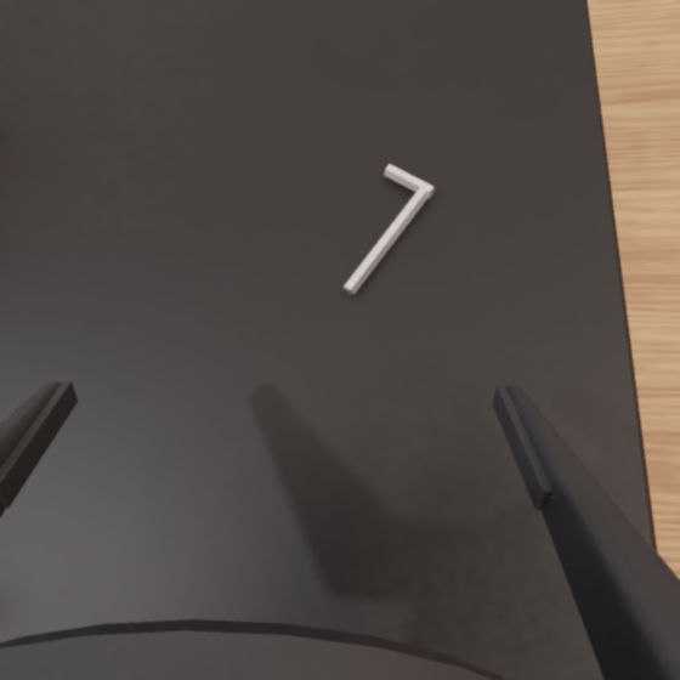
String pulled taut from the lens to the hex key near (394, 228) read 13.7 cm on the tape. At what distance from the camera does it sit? 13.7 cm
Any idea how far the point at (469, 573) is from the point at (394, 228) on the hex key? 8.6 cm
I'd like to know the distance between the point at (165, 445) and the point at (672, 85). 88.4 cm
